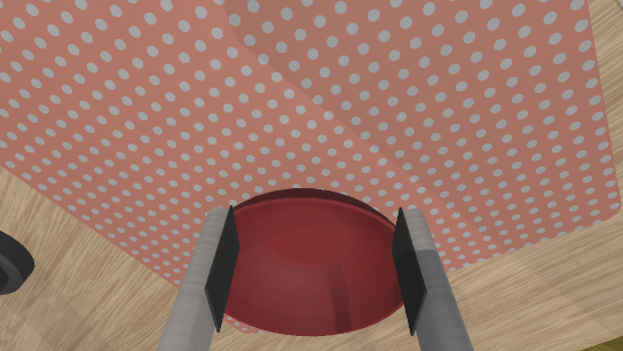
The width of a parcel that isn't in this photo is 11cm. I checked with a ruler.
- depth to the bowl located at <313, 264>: 32cm
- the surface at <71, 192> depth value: 28cm
